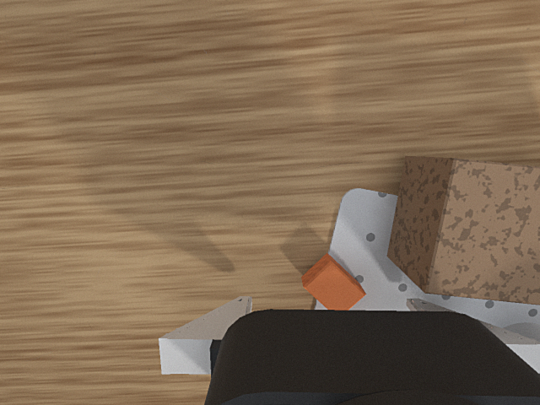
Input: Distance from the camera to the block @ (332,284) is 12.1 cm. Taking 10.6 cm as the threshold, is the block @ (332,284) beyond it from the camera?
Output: Yes
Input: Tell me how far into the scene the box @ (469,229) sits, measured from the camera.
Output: 9 cm from the camera.
